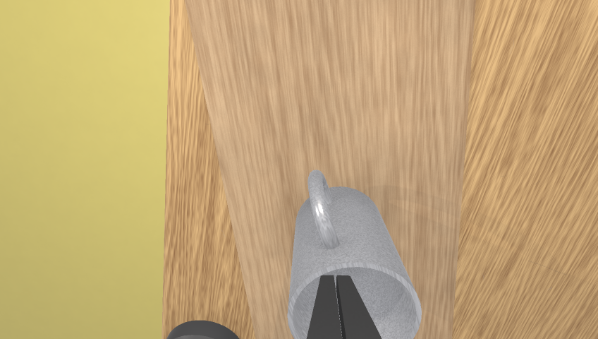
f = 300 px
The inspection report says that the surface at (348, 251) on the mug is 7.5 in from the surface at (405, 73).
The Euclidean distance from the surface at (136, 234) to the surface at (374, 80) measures 62.1 in.
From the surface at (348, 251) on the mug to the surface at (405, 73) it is 7.5 in.
